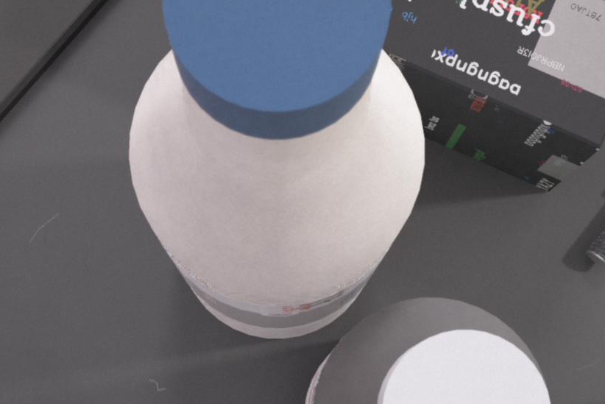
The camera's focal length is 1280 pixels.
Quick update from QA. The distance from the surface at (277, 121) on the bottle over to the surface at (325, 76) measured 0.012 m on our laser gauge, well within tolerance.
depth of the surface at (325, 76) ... 0.206 m.
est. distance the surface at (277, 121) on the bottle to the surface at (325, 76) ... 0.012 m.
